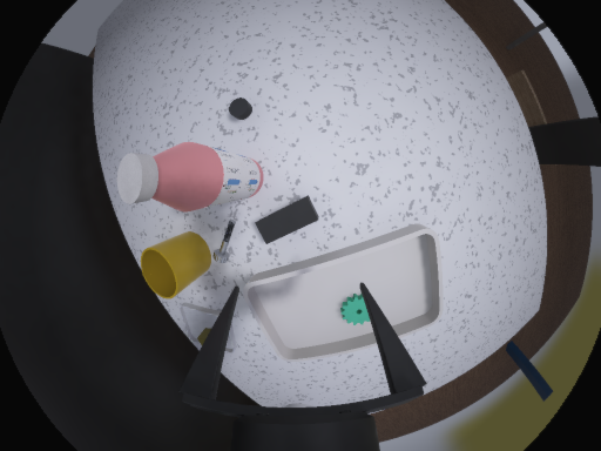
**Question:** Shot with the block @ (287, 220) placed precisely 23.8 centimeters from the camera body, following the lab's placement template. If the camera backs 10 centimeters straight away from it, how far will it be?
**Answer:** 33.8 centimeters

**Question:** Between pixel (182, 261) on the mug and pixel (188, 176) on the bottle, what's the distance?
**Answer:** 15.5 centimeters

